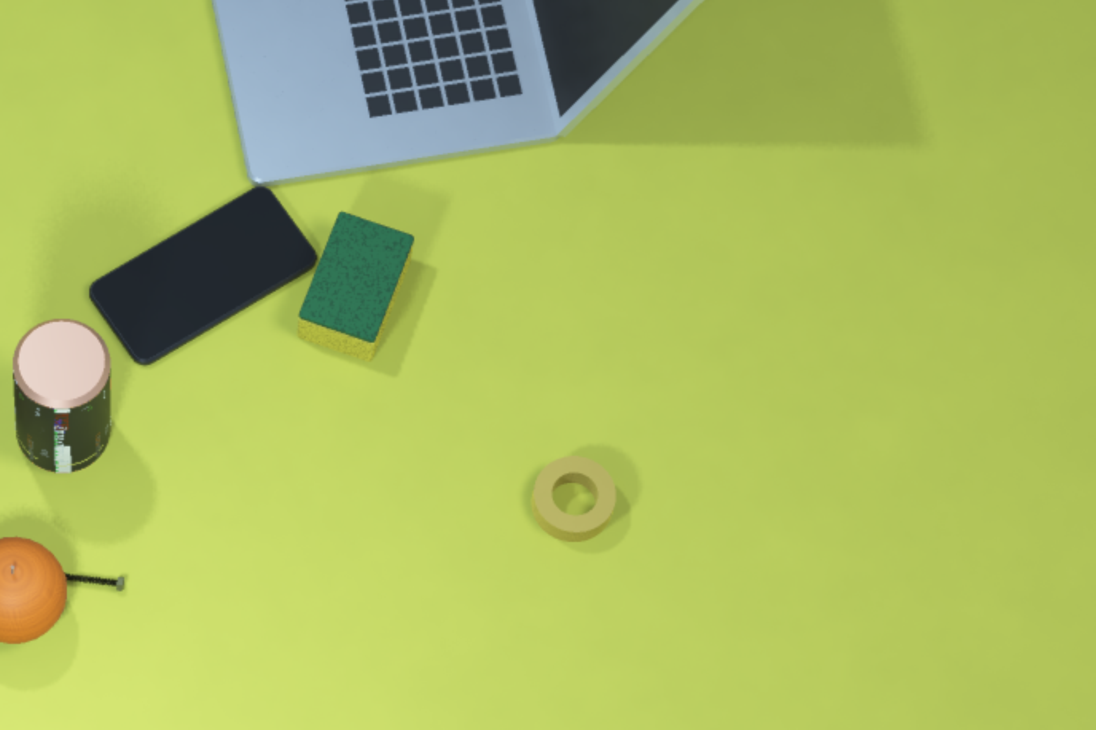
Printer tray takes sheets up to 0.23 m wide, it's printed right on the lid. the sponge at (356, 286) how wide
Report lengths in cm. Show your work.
Distance ~ 303.3 cm
Edge pixels: (315, 270), (394, 301)
Apparent span = sqrt((394 - 315)**2 + (301 - 270)**2) = 85 px
Focal length ~ 4350 px
True span = distance * apparent span / focal length = 303.3 * 85 / 4350 = 5.9 cm
